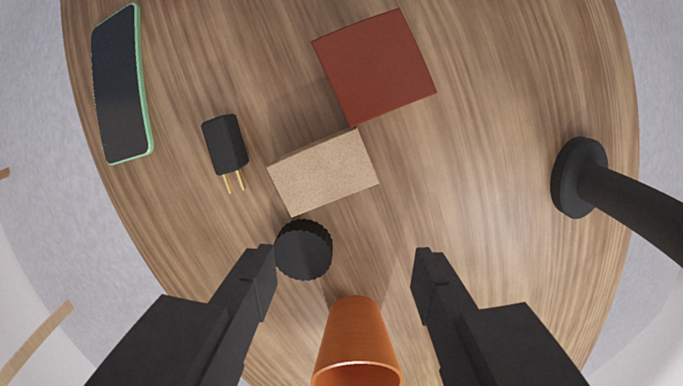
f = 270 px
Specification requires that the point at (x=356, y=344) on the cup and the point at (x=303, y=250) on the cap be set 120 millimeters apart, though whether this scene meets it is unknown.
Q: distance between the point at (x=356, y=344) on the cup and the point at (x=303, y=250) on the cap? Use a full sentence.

As the crow flies, the point at (x=356, y=344) on the cup to the point at (x=303, y=250) on the cap is 90 millimeters.

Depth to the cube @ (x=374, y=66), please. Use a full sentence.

The distance between the lens and the cube @ (x=374, y=66) is 138 millimeters.

